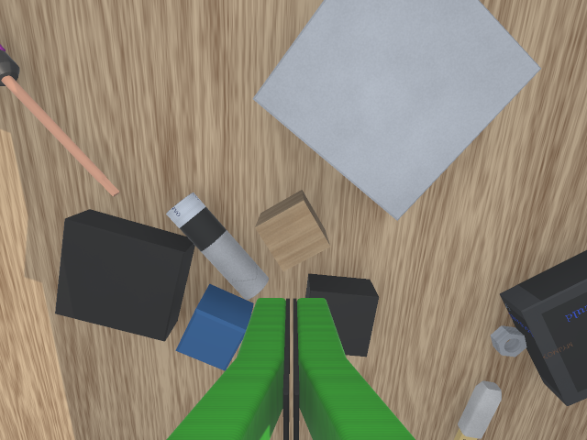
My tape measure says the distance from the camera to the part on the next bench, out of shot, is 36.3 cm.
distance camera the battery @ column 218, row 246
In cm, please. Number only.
16.2
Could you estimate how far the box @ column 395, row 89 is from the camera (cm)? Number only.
11.9
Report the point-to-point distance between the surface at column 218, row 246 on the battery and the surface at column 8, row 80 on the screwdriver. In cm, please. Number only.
12.7
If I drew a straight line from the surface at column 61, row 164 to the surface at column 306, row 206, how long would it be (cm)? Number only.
13.7
